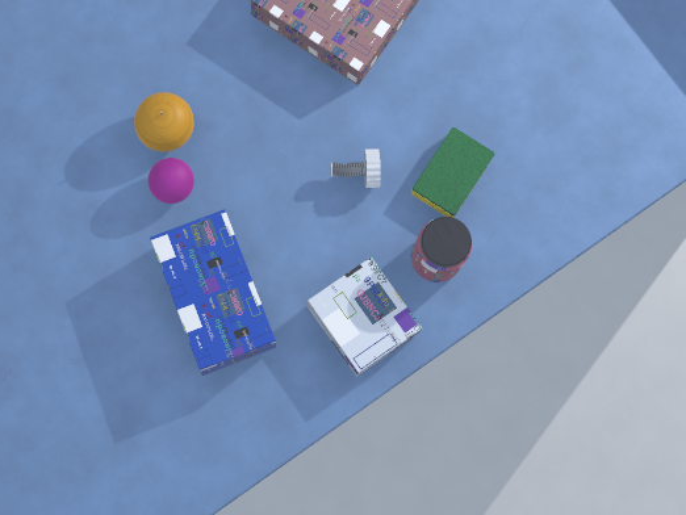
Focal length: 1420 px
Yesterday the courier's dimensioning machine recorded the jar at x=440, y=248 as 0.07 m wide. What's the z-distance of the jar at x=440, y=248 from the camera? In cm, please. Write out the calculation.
Real size ≈ 7.0 cm, as given
Edge pixels: (418, 238), (464, 261)
Size in the image = √((464 - 418)² + (261 - 238)²) = 51 px
Distance from the camera = focal length · real size / size in the image = 1420 · 7.0 / 51 = 194.9 cm
